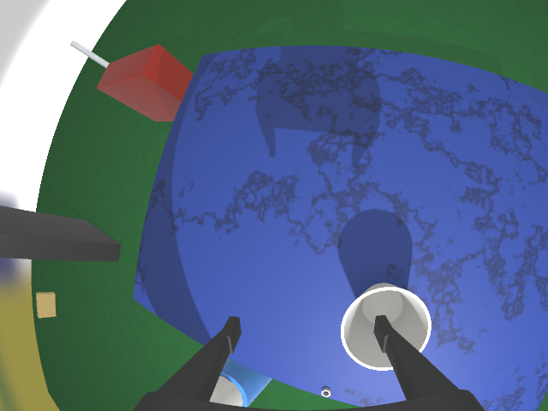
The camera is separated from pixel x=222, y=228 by 386 millimetres.
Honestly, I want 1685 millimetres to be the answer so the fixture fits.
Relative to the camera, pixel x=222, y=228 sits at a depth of 386 millimetres.
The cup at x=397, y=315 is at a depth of 266 millimetres.
